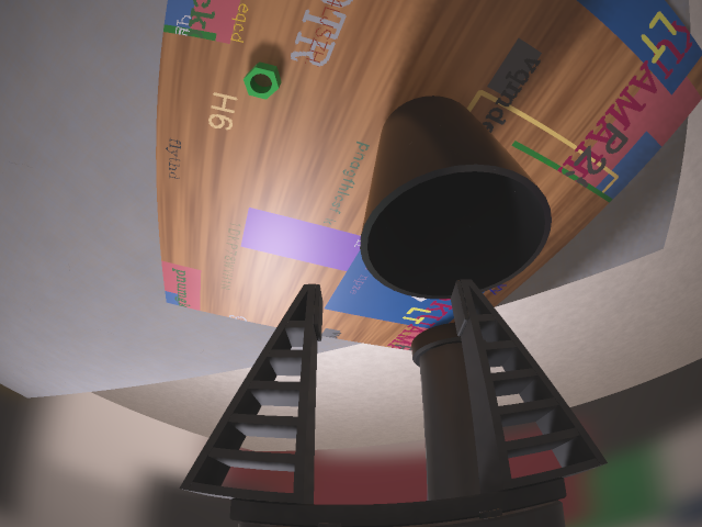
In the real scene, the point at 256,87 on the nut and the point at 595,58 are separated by 18.2 cm, point to point.
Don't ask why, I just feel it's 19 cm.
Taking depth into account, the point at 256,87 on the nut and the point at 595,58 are 18.2 cm apart.
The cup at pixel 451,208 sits 19.7 cm from the camera.
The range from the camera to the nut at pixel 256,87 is 16.3 cm.
